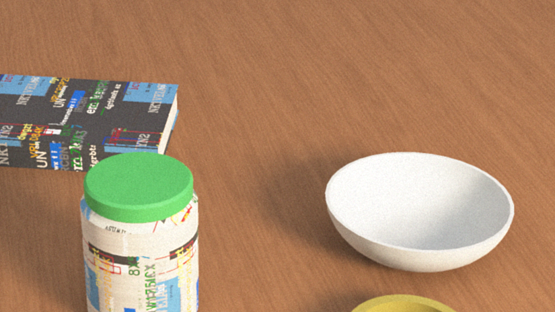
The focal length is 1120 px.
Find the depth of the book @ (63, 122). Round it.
104 centimeters
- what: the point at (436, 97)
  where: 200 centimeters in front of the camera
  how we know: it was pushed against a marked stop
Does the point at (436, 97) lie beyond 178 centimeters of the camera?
Yes
